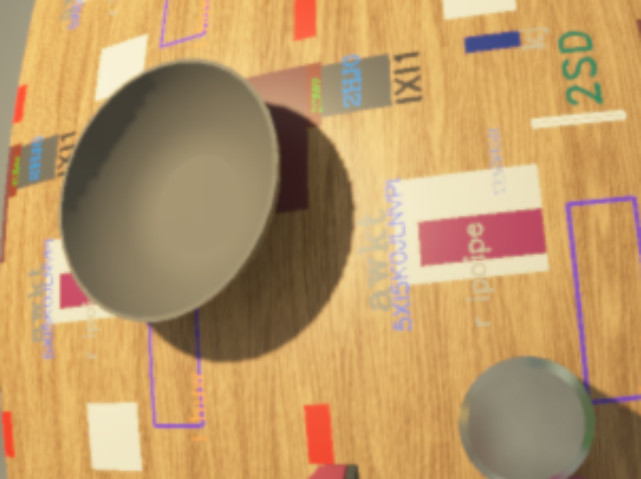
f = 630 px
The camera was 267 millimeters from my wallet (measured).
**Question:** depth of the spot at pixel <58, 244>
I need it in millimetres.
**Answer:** 494 millimeters from the camera.

